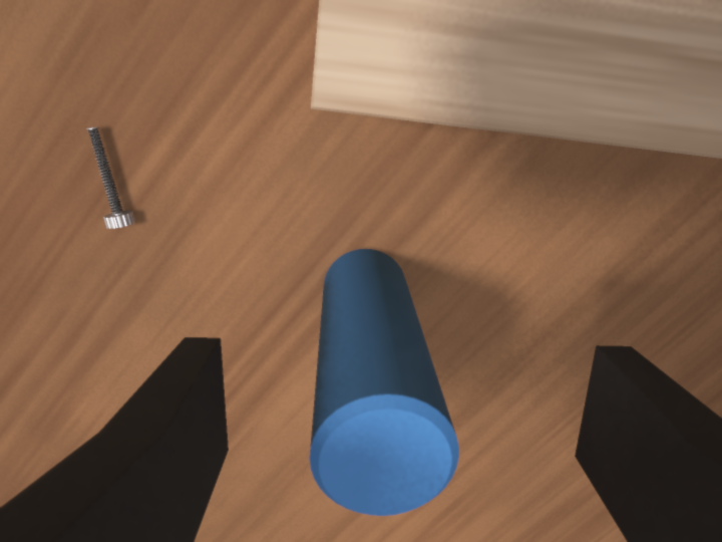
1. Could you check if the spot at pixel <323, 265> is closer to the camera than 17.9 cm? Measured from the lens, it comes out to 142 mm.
Yep
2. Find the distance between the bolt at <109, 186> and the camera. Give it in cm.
That's 12.8 cm.
